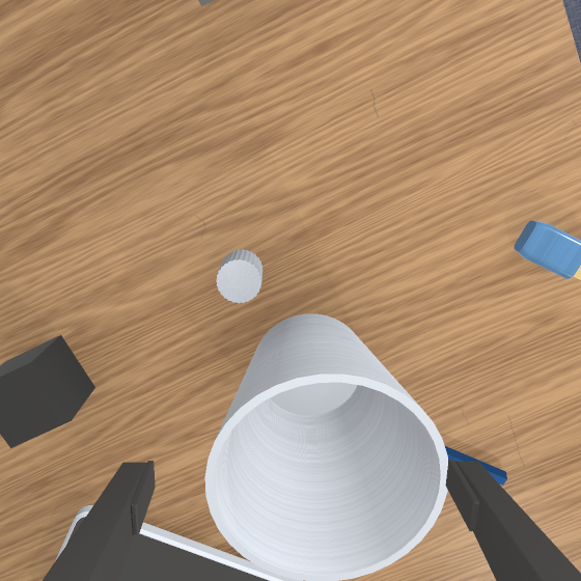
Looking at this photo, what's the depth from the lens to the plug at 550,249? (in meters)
approx. 0.236 m
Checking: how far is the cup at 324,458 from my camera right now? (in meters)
approx. 0.236 m
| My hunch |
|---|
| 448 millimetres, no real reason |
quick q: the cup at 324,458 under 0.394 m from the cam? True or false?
true
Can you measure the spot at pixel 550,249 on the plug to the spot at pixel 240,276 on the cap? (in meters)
approx. 0.145 m
